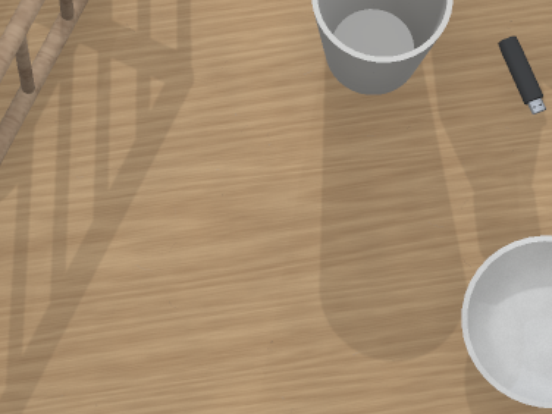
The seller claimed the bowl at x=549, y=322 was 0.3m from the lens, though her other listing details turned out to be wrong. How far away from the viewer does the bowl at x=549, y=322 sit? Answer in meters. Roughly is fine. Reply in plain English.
Somewhere near 1.5m.
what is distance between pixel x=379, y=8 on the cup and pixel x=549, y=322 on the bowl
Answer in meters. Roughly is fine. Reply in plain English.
0.2m
